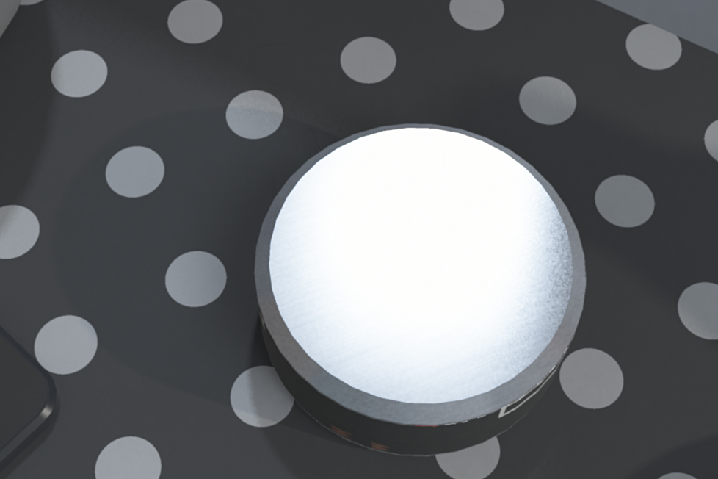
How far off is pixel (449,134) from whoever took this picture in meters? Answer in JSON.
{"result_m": 0.323}
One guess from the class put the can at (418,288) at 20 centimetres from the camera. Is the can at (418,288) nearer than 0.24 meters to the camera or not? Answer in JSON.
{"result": false}
